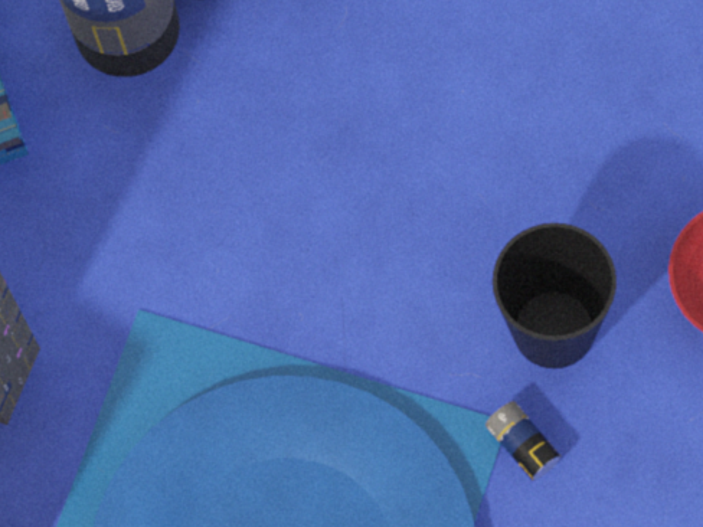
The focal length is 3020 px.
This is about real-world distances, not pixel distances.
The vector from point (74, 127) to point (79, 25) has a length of 0.09 meters.
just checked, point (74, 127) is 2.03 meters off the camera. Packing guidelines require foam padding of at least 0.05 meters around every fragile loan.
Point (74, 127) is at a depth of 2.03 meters.
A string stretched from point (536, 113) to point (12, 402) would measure 0.4 meters.
